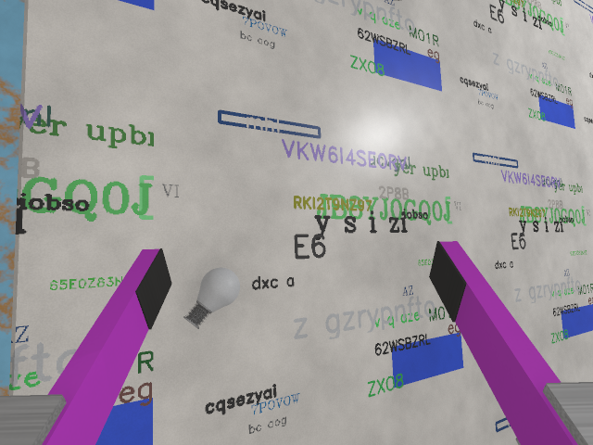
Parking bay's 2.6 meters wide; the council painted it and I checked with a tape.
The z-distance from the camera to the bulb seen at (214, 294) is 0.198 meters.
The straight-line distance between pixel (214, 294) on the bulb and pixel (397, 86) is 0.25 meters.
